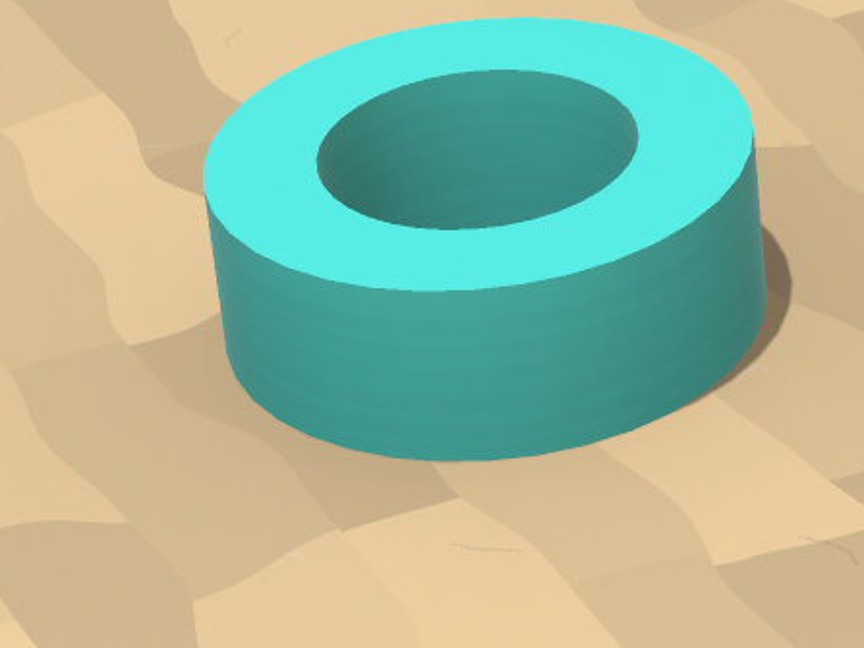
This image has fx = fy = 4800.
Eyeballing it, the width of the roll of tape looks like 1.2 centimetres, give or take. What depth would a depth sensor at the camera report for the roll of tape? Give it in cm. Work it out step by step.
True span ≈ 5.3 cm
Edge pixels: (215, 269), (758, 209)
Span in the image = √((758 - 215)² + (269 - 209)²) = 546 px
Distance from the camera = focal length · true span / span in the image = 4800 · 5.3 / 546 = 46.6 cm
